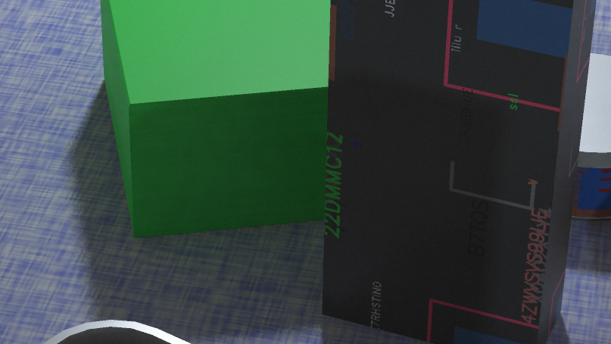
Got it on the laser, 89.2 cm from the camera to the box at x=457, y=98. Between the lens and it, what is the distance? 89.2 cm
